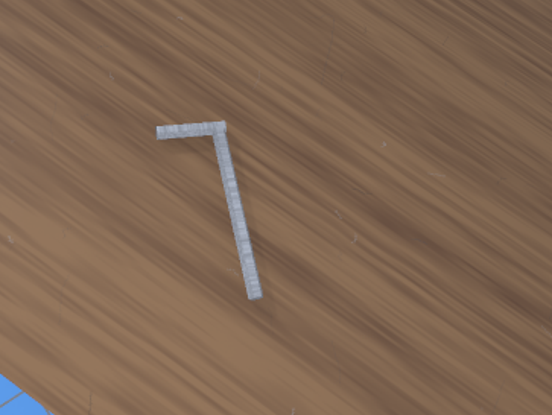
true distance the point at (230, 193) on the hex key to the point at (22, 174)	2.7 in.
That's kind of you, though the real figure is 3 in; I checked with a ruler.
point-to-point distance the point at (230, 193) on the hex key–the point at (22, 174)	3 in.
